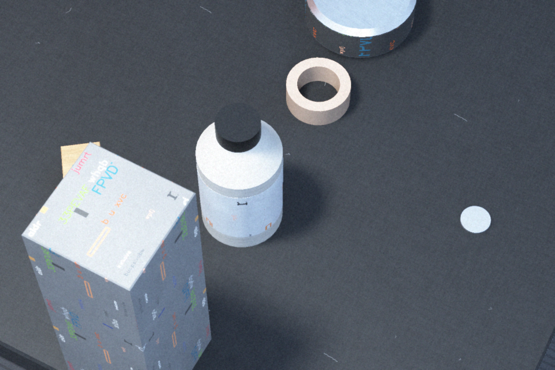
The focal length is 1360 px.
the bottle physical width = 5.6 cm
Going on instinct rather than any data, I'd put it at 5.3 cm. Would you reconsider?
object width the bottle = 5.6 cm
